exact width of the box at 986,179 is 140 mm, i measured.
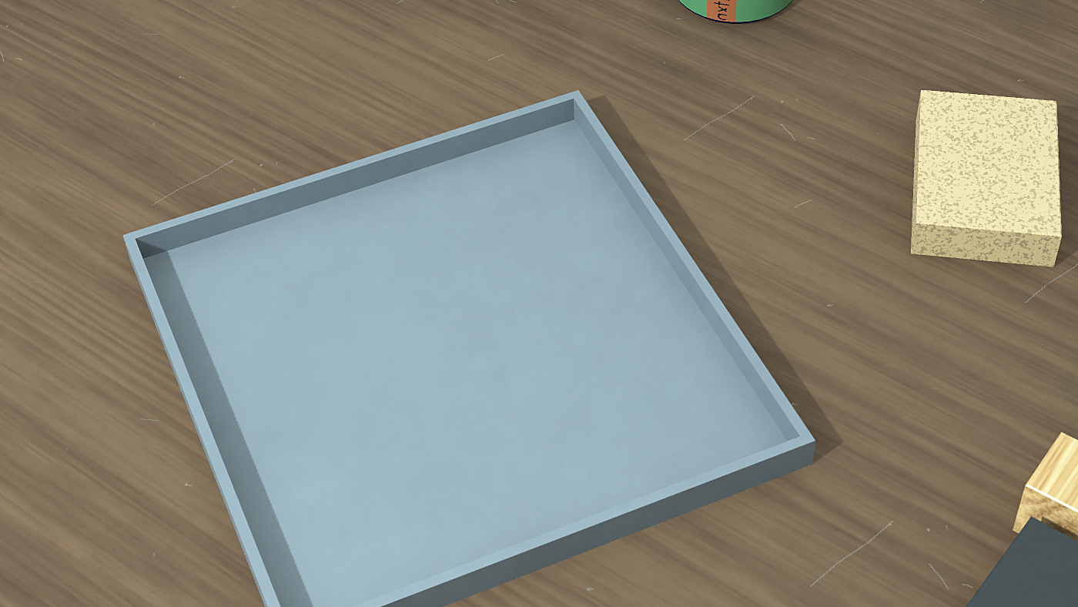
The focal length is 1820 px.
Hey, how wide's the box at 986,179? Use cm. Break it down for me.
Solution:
Real size ≈ 14.0 cm (your figure)
So the width is 14.0 cm.
